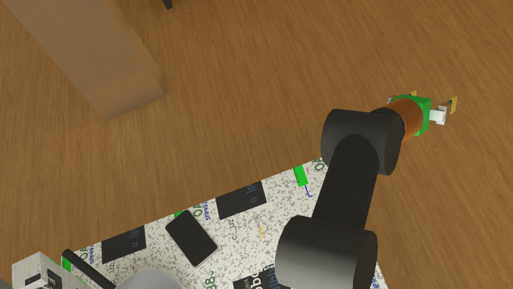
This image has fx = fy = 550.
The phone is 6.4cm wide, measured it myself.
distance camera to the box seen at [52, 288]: 101.3cm
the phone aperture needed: 6.4cm
